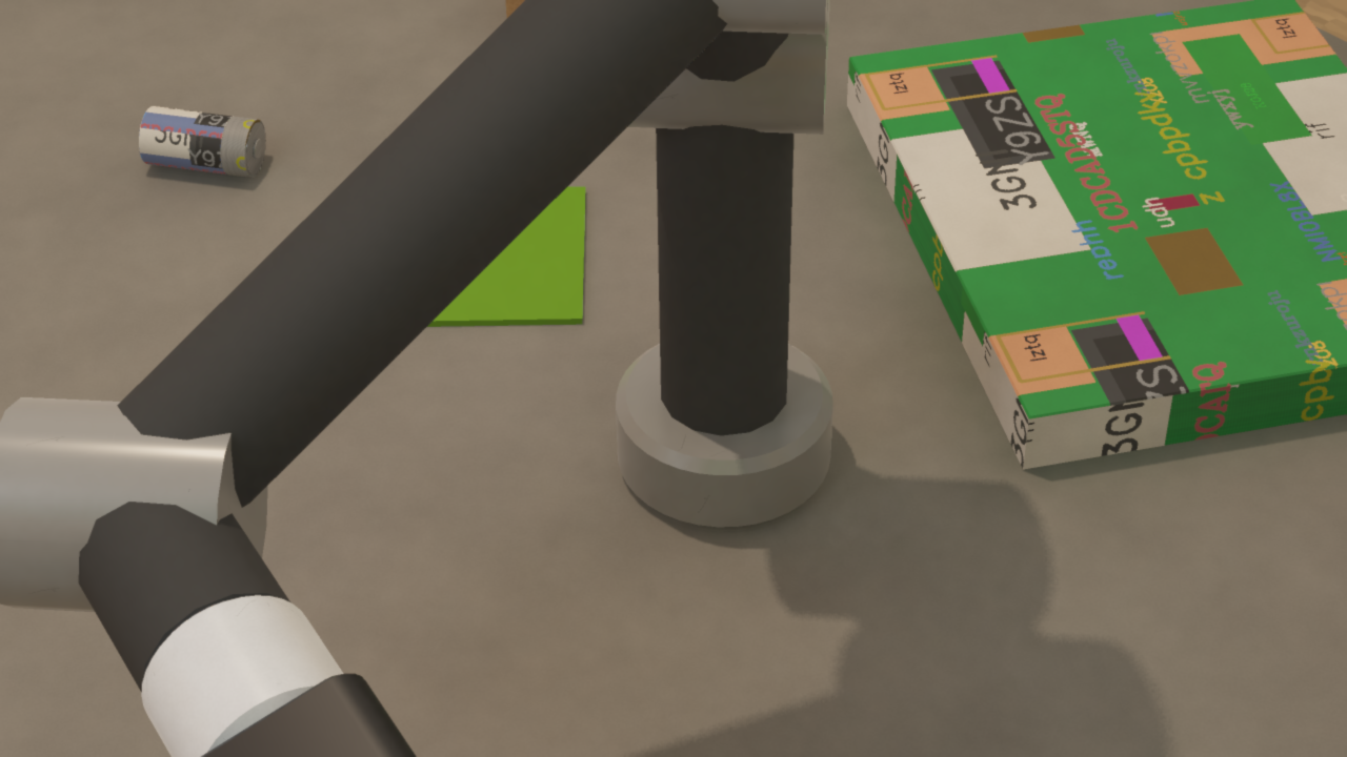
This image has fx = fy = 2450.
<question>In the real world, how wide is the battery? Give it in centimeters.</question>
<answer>Close to 2.5 cm.</answer>
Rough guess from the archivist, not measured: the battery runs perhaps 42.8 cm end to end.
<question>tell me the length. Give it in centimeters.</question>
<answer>About 5.5 cm, I think.</answer>
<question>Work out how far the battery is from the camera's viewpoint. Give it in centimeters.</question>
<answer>It's roughly 107.6 cm from the lens.</answer>
